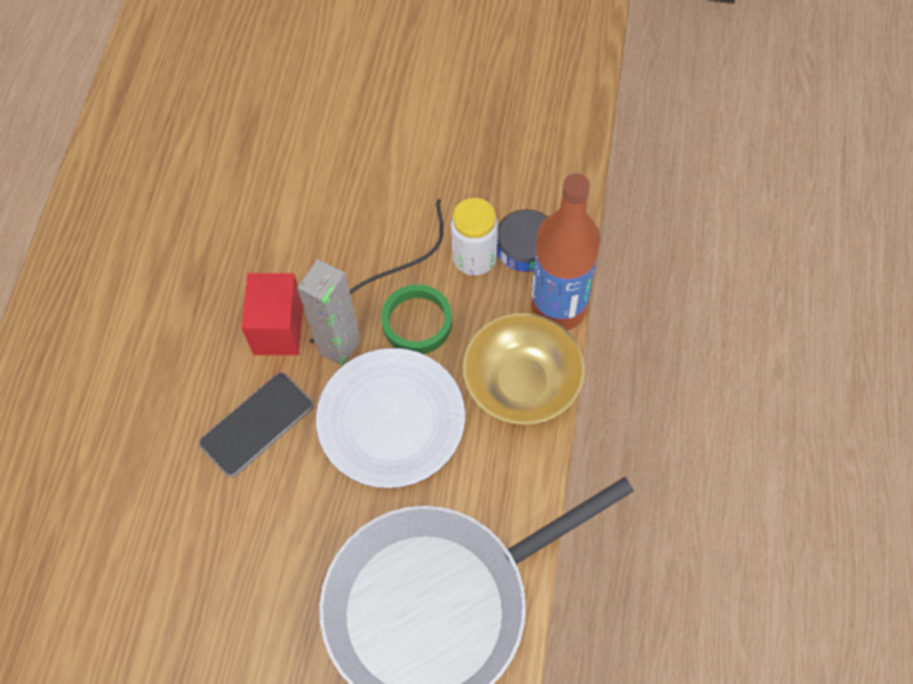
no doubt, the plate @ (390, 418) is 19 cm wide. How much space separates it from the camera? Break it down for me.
Real span ≈ 19.0 cm (from the question)
Opposite edges: (339, 468), (441, 367)
Span in pixels = √((441 − 339)² + (468 − 367)²) = 144 px
Focal length ≈ 1090 px
Distance = focal length × real span / span in pixels = 1090 × 19.0 / 144 = 143.8 cm
